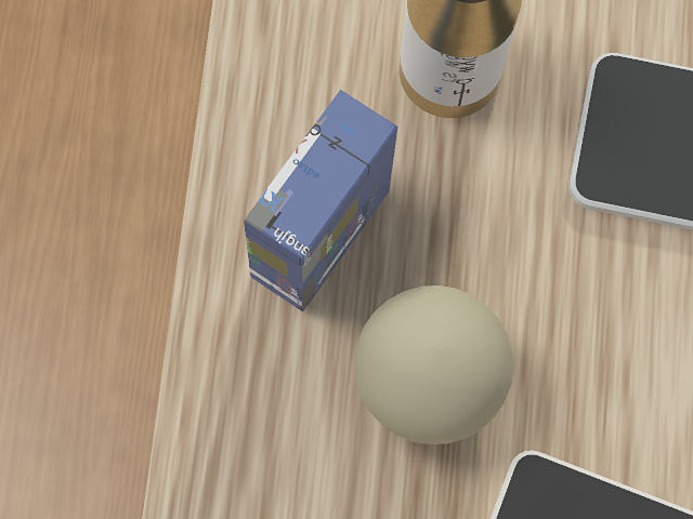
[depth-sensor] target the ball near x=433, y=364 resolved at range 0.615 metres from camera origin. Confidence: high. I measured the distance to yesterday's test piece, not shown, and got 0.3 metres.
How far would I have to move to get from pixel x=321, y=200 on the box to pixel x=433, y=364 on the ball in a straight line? 0.071 metres.
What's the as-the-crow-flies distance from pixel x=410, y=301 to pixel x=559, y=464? 0.09 metres.
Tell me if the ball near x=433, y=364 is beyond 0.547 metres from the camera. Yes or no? Yes.
